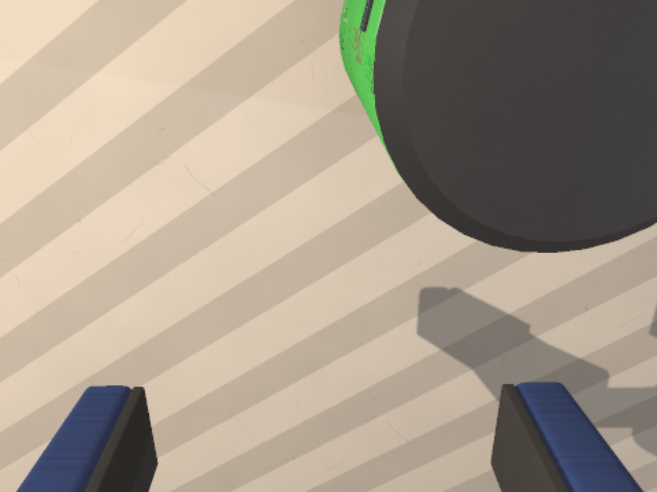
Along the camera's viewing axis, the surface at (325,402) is 26.4 cm out.
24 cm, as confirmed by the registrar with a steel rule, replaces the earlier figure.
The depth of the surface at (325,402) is 24 cm.
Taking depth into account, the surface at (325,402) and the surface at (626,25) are 19.6 cm apart.
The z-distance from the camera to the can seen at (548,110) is 8 cm.
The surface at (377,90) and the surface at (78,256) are 16.6 cm apart.
